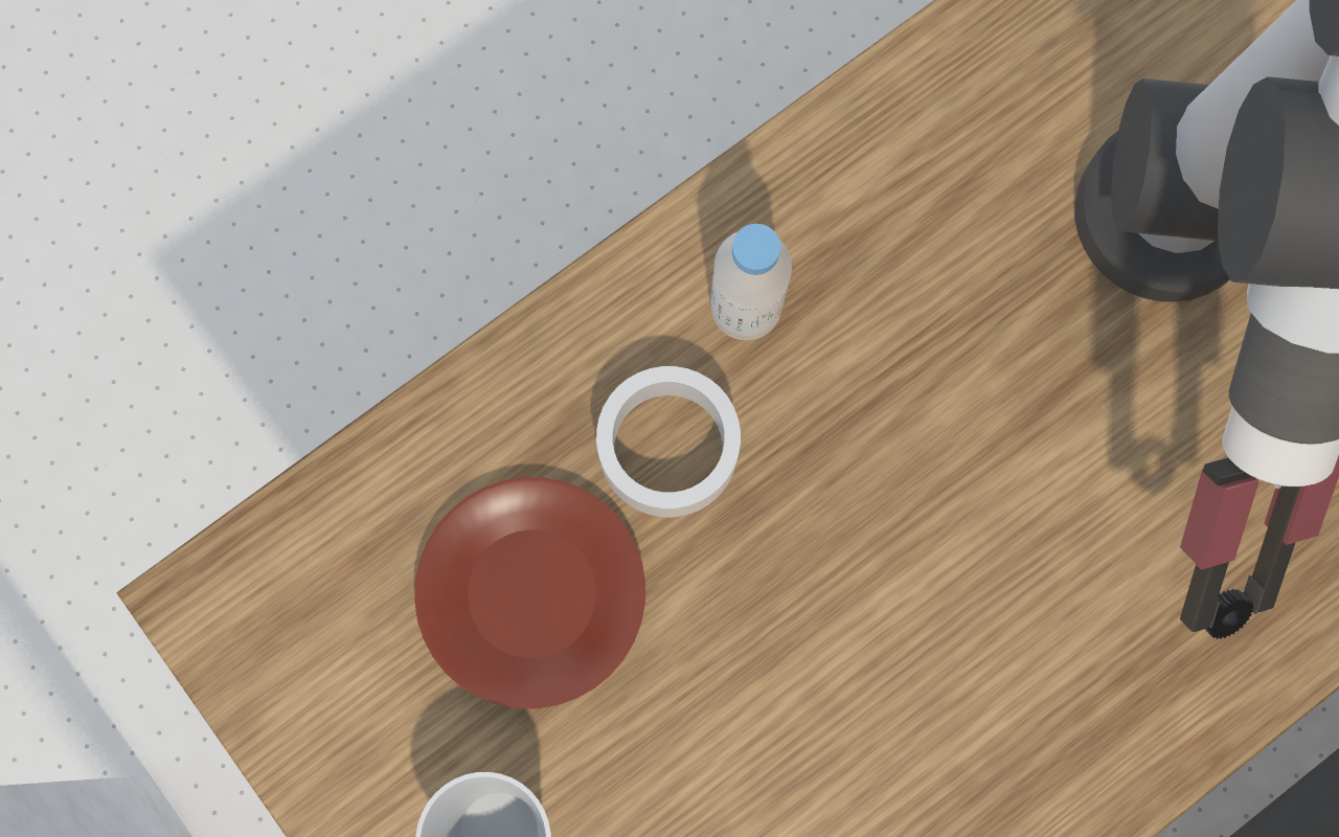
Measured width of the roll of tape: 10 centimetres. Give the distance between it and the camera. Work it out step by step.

Physical size ≈ 10.0 cm, as given
Edge pixels: (596, 441), (740, 441)
Size in pixels = 740 - 596 = 144 px
Focal length ≈ 1740 px
Distance = focal length * physical size / size in pixels = 1740 * 10.0 / 144 = 120.8 cm
